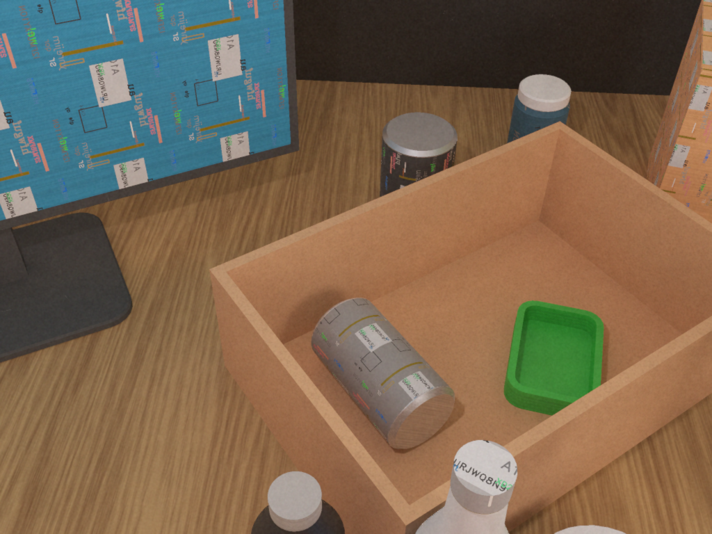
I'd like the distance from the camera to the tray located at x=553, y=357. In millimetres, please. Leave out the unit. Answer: 716
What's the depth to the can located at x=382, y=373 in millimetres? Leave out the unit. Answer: 625
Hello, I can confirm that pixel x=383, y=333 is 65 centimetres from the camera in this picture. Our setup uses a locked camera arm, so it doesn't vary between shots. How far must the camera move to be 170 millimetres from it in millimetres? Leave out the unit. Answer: 480
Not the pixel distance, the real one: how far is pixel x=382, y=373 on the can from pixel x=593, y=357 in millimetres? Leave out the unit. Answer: 201
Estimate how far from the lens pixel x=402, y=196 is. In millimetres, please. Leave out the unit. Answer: 695
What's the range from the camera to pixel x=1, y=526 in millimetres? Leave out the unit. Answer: 597
